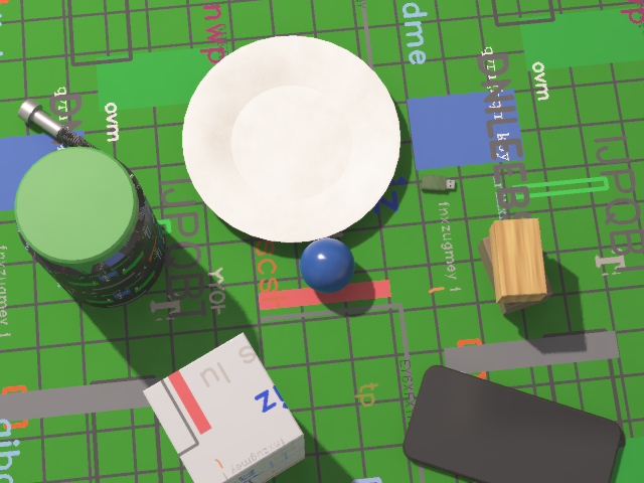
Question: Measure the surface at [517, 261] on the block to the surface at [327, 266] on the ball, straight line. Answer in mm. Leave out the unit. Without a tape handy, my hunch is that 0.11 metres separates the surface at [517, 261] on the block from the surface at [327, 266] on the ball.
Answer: 142

